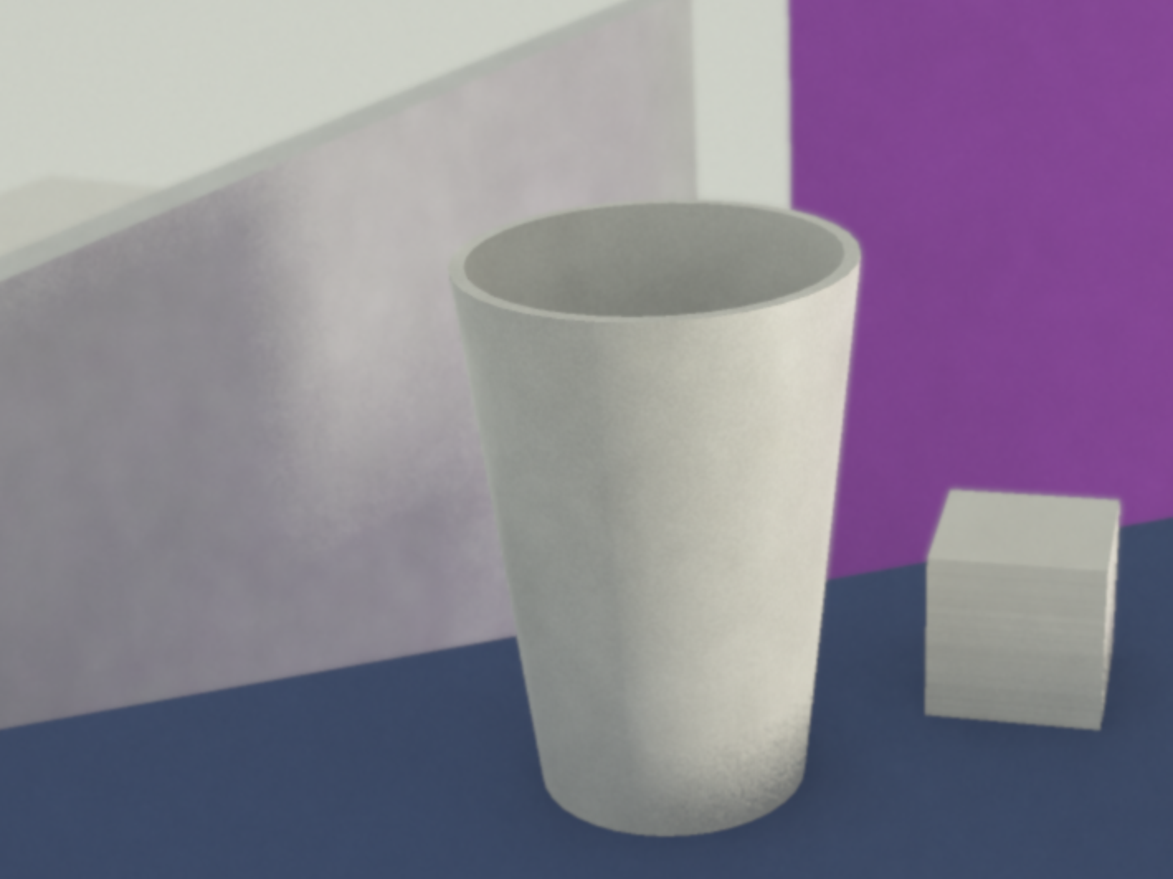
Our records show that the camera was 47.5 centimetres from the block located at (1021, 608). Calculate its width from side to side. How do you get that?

Depth = 47.5 cm (from the question)
Opposite edges: (928, 603), (1112, 615)
Size in the image = sqrt((1112 - 928)^2 + (615 - 603)^2) = 184 px
Focal length ≈ 2250 px
Actual size = depth * size in the image / focal length = 47.5 * 184 / 2250 = 3.9 cm
